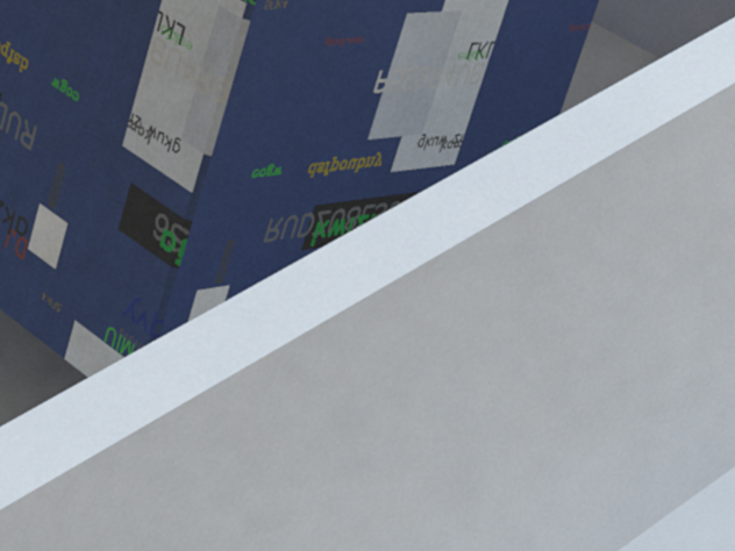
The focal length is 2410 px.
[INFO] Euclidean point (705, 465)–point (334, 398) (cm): 9.6
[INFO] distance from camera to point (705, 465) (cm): 35.3
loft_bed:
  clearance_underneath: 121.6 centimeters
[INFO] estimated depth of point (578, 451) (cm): 32.3
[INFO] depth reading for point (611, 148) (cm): 29.4
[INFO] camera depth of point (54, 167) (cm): 32.7
